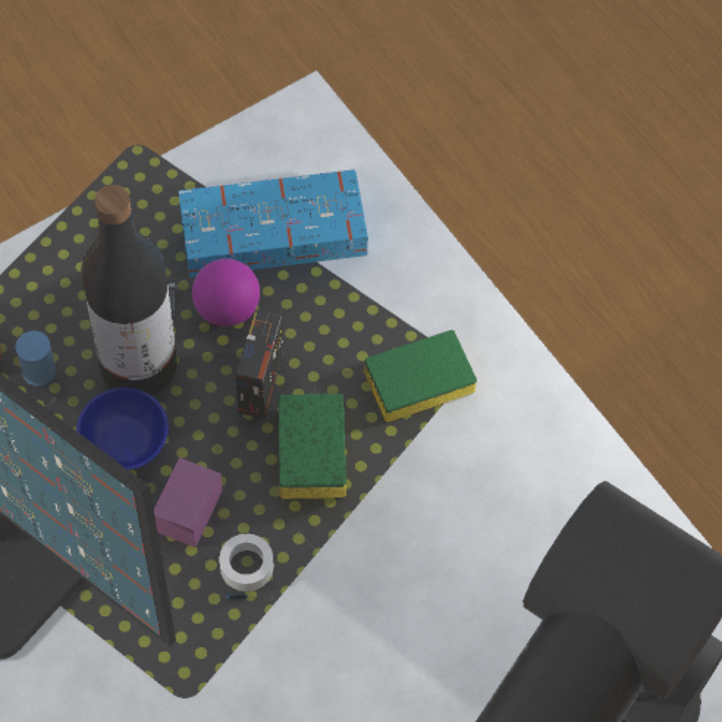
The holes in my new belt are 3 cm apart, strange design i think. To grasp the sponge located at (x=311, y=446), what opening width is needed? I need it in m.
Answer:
0.06 m
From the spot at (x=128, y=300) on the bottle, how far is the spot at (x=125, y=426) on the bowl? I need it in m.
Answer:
0.19 m
